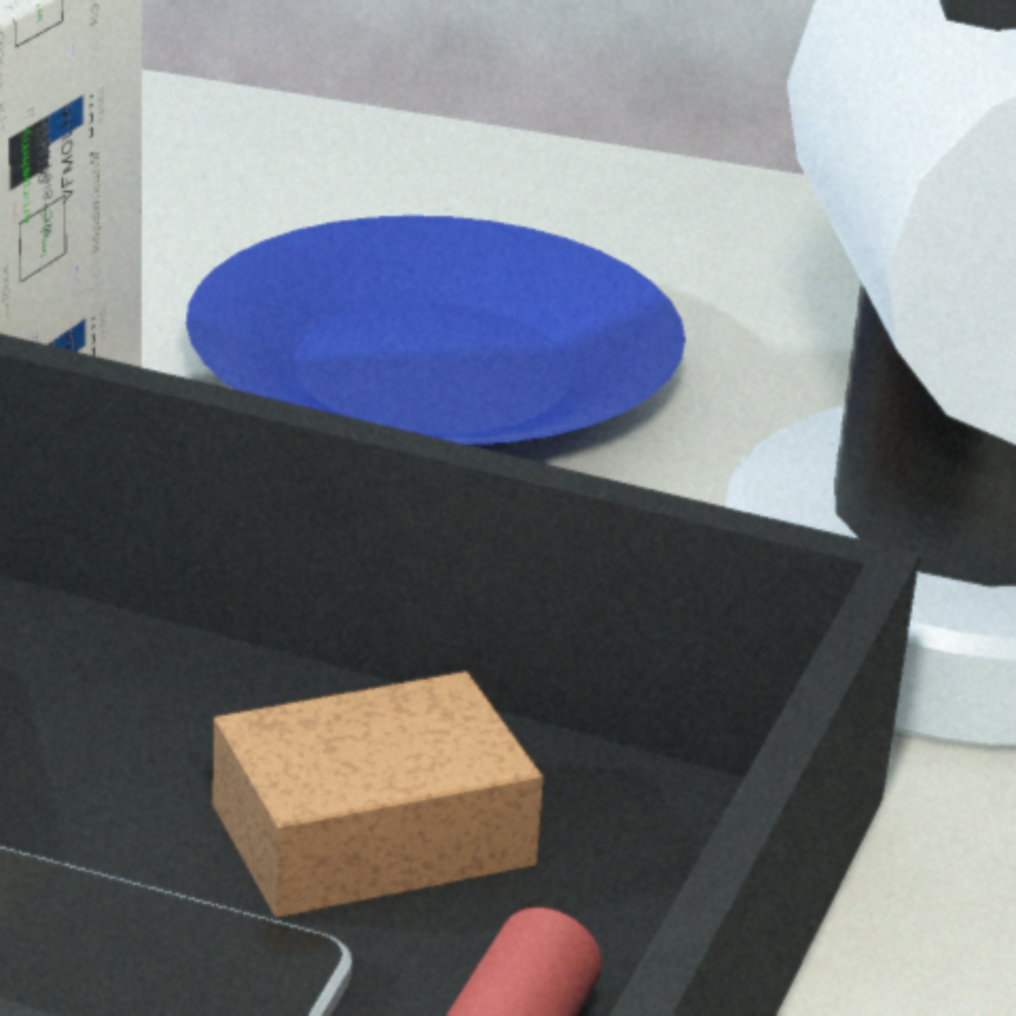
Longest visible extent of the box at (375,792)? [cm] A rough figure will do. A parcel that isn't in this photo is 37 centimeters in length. 8 centimeters or so.
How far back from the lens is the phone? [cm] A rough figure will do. Close to 72 centimeters.
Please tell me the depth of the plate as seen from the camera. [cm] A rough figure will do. The depth is 101 centimeters.
